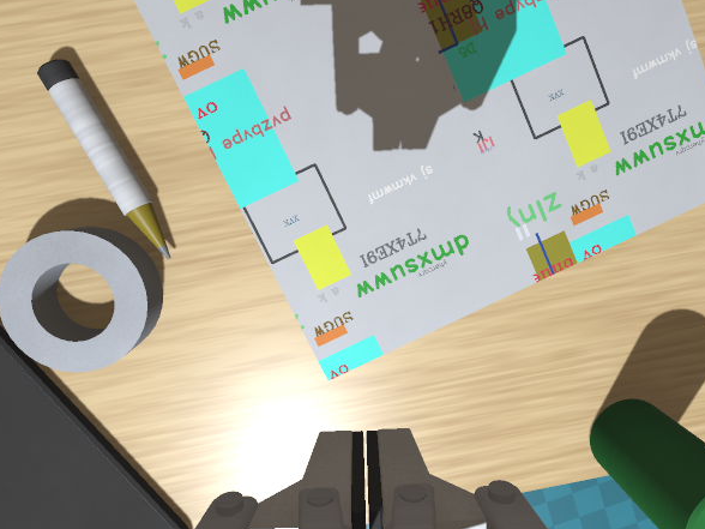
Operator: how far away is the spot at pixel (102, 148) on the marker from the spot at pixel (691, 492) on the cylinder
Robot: ~10 in
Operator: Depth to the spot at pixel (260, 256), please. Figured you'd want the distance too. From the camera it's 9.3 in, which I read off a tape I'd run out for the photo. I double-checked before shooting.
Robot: 9.3 in
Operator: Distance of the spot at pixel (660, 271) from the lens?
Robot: ~9.5 in
